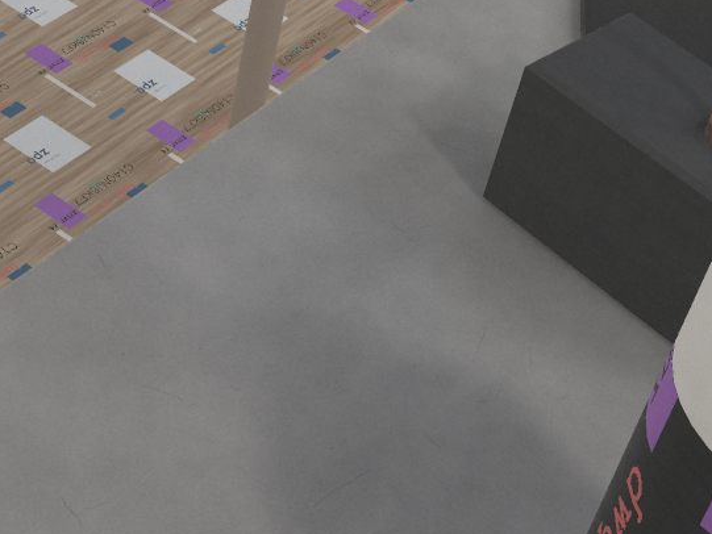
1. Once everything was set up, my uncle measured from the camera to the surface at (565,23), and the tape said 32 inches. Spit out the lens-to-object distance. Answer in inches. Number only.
32
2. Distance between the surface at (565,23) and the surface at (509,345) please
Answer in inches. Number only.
8.4
